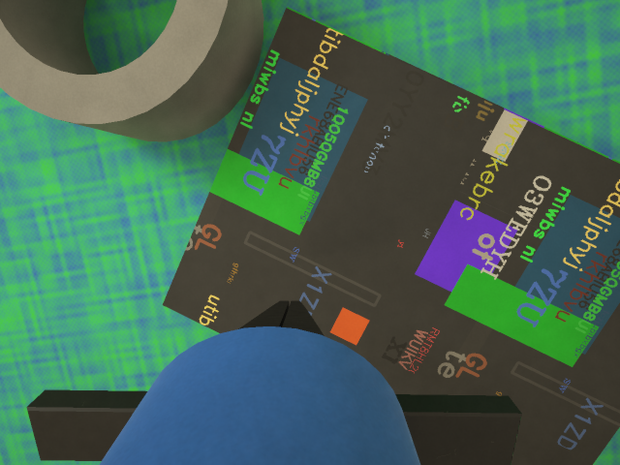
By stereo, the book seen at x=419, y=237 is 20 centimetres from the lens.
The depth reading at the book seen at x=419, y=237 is 20 centimetres.
